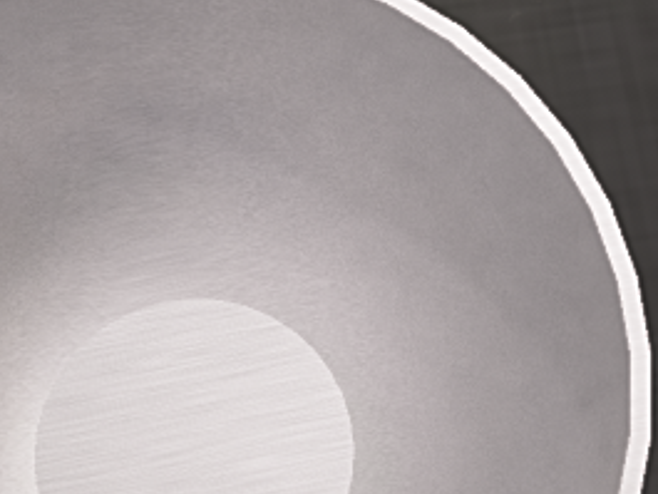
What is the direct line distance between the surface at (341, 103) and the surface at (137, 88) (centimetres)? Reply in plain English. Straight-line distance, the surface at (341, 103) to the surface at (137, 88): 3.6 centimetres.
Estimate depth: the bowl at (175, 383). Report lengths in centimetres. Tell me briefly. The bowl at (175, 383) sits 37.4 centimetres from the camera.
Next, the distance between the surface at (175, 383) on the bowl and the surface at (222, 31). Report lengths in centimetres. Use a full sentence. Between the surface at (175, 383) on the bowl and the surface at (222, 31), the distance is 6.5 centimetres.
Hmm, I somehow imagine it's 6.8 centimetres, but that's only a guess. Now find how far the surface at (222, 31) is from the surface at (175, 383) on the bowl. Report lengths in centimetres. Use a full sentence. From the surface at (175, 383) on the bowl to the surface at (222, 31) it is 6.5 centimetres.
